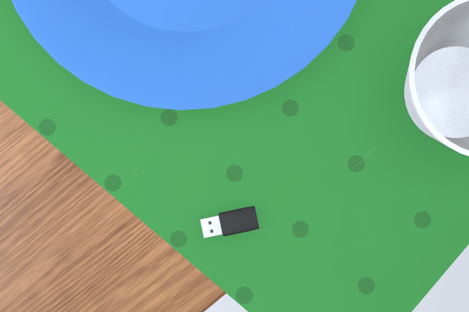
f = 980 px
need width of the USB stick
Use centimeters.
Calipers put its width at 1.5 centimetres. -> 1.5 centimetres
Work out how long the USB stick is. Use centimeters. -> 3.5 centimetres
